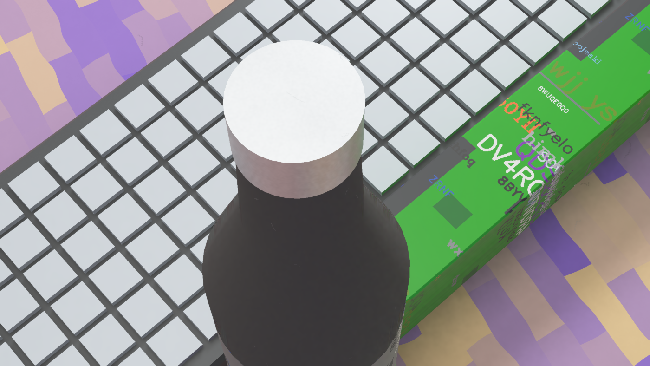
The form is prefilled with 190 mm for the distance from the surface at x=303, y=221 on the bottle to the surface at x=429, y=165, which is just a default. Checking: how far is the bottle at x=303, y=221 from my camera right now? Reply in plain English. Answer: It's 247 mm away.
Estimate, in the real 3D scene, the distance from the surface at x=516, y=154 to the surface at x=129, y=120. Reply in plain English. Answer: I get 167 mm.
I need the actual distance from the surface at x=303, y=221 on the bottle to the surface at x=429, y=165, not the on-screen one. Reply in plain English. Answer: Just about 189 mm.
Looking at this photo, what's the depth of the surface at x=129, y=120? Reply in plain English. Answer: Approximately 471 mm.
